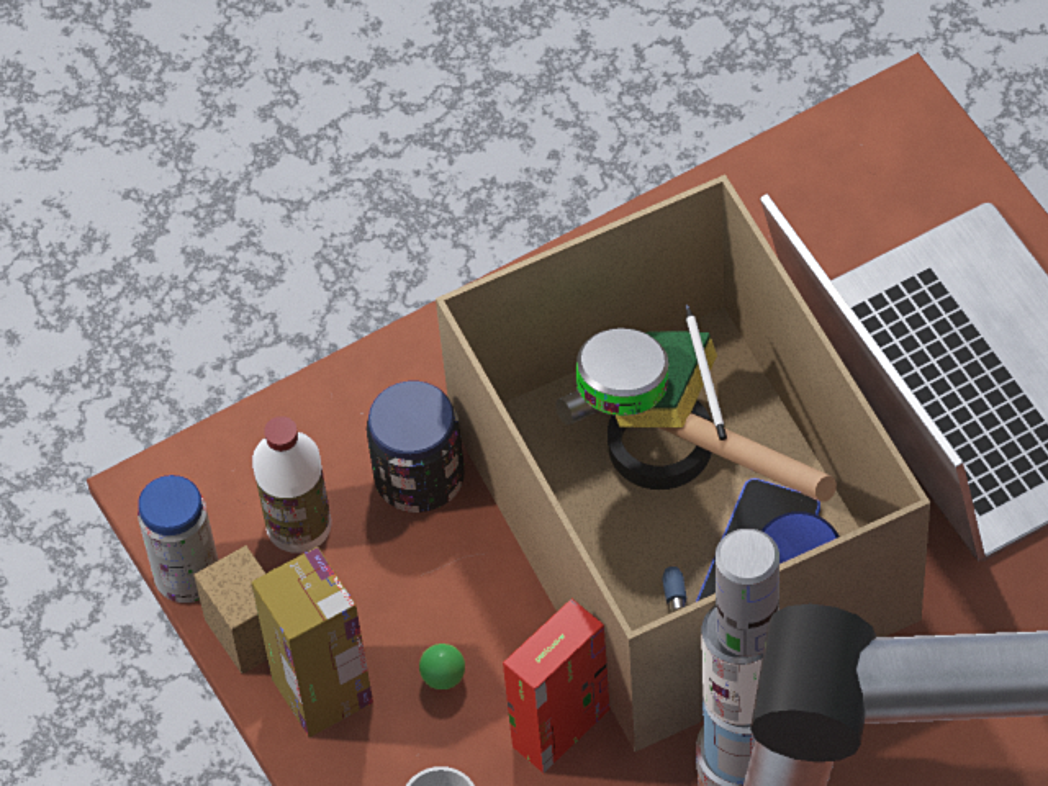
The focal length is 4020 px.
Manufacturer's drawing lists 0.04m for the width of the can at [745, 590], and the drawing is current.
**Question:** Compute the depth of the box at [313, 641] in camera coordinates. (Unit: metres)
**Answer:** 2.78m

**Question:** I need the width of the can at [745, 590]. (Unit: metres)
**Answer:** 0.04m

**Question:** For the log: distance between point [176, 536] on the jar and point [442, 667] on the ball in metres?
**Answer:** 0.21m

